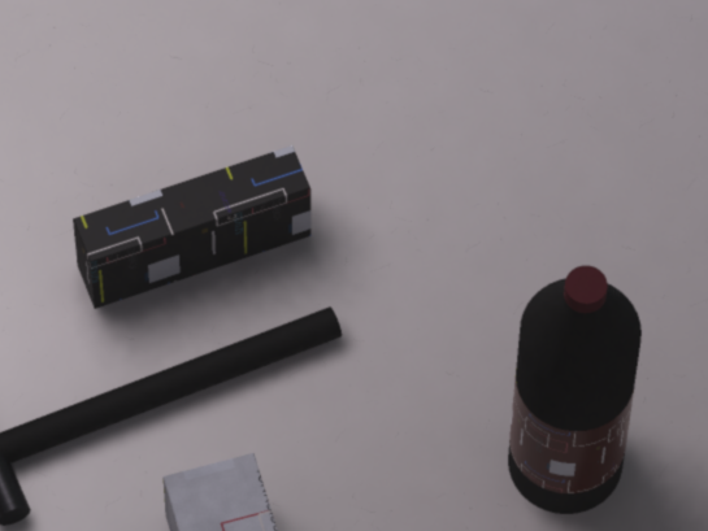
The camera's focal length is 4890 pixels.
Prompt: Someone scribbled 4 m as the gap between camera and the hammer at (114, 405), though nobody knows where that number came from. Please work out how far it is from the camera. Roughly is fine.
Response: 3.7 m

